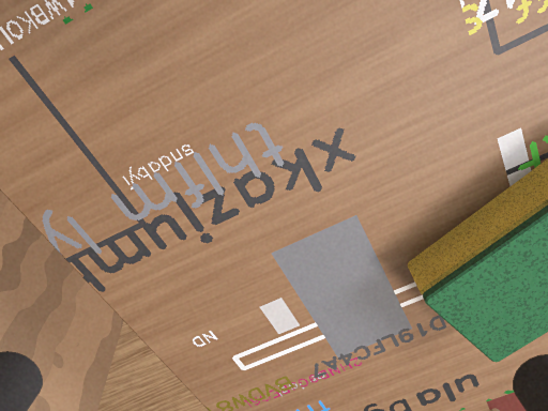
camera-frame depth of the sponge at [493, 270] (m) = 0.235
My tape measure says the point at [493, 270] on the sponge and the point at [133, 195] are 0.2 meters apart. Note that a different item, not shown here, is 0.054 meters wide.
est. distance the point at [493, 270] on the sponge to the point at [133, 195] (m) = 0.2
